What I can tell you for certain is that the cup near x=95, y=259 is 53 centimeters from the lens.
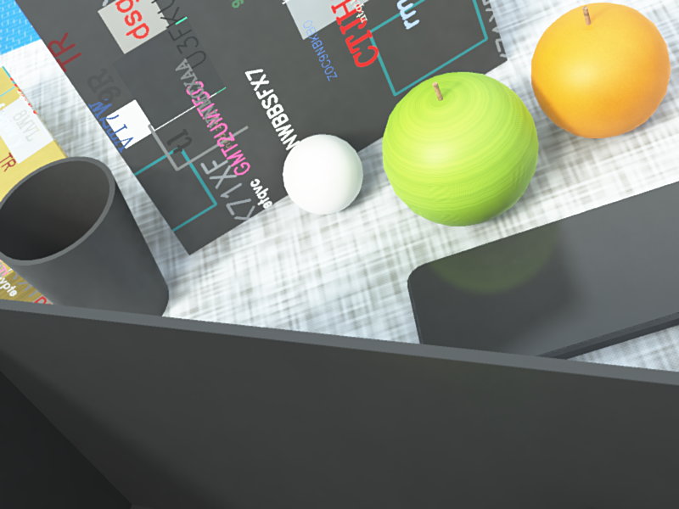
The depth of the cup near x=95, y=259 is 53 centimeters.
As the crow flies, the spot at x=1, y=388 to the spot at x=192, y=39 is 18 centimeters.
